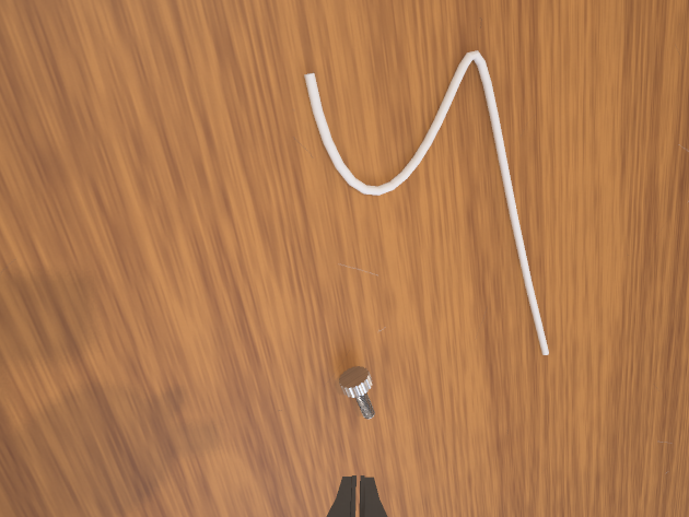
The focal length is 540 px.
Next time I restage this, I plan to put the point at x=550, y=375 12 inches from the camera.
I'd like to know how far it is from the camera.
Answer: Around 21 inches.
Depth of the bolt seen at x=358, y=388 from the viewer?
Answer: Around 15.8 inches.
